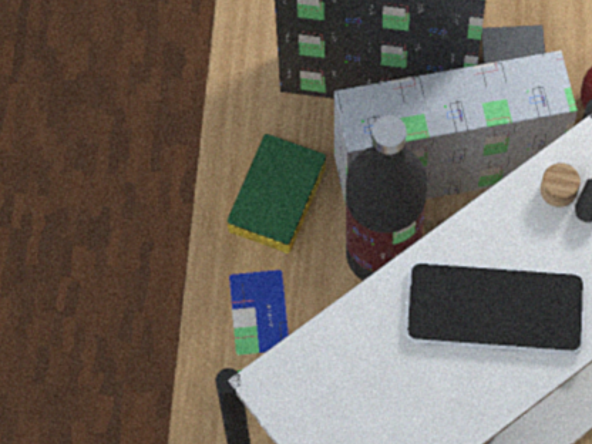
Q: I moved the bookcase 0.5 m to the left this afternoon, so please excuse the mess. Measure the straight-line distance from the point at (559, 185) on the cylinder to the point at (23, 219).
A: 1.44 m
